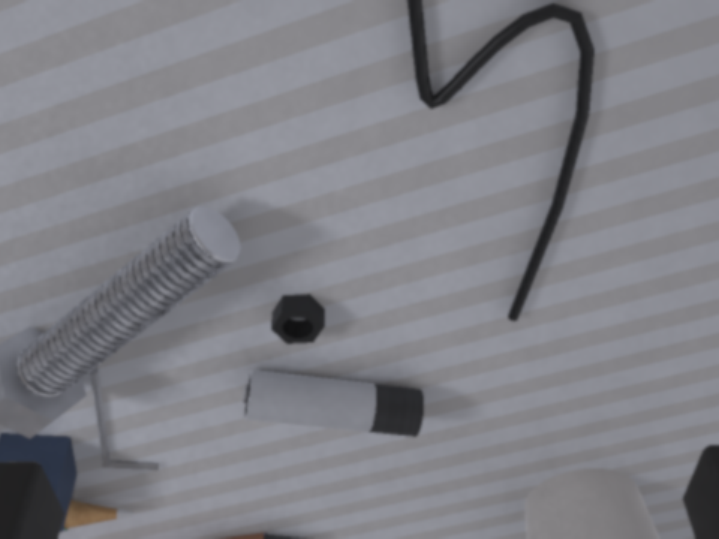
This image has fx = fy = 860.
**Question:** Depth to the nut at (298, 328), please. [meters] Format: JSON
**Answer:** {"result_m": 0.3}

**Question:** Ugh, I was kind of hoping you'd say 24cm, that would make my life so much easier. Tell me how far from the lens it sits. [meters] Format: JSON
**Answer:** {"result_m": 0.3}

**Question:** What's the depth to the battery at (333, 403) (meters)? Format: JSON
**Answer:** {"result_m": 0.312}

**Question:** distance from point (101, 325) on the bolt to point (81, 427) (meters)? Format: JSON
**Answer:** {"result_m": 0.092}

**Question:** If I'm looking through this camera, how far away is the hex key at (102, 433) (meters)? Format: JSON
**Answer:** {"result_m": 0.341}

